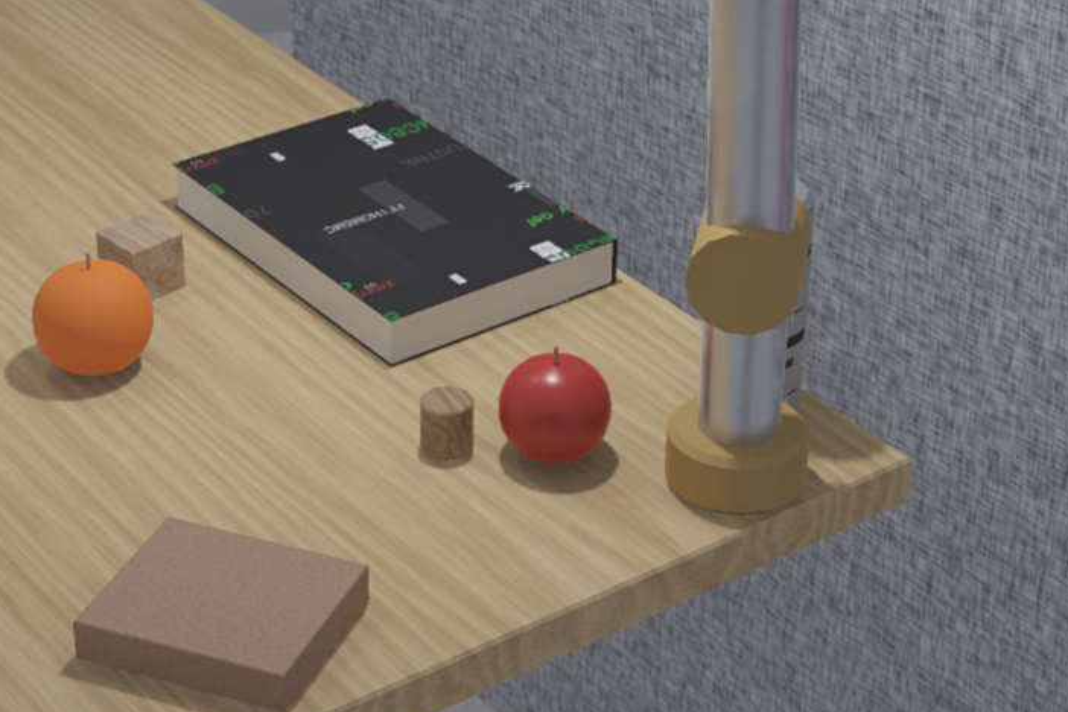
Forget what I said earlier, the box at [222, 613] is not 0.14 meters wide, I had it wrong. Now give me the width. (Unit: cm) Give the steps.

Depth ≈ 124.8 cm
Edges: (108, 584), (336, 641)
Size in pixels = sqrt((336 - 108)^2 + (641 - 584)^2) = 235 px
Focal length ≈ 2590 px
Actual size = depth * size in pixels / focal length = 124.8 * 235 / 2590 = 11.3 cm
